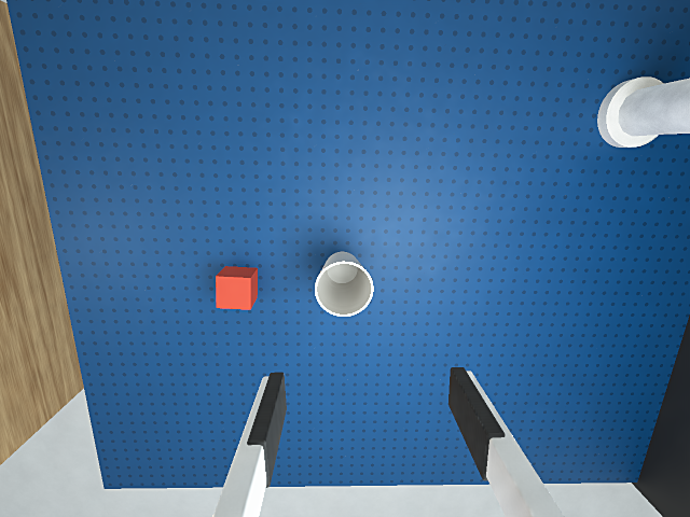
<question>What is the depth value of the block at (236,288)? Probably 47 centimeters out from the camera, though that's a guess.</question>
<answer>~49.9 centimeters.</answer>
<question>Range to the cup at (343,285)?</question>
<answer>~54.2 centimeters.</answer>
